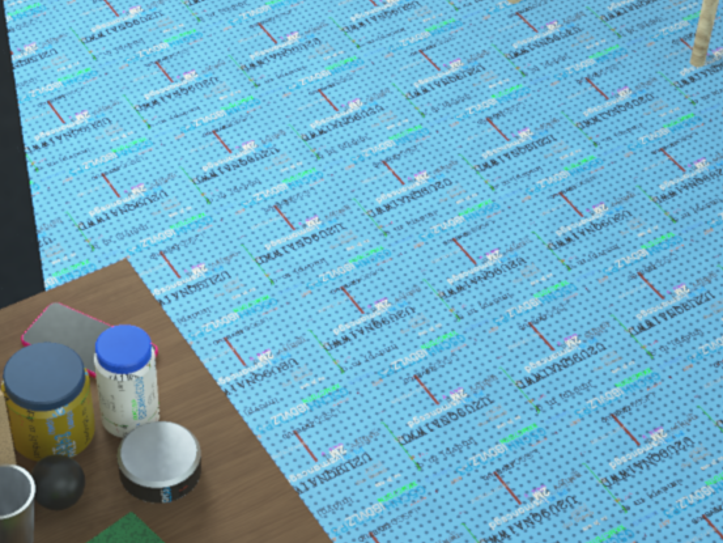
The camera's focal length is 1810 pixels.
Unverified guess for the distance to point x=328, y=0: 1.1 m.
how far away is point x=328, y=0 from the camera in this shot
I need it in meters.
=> About 3.54 m.
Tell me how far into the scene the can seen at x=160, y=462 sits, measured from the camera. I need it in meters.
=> About 1.82 m.
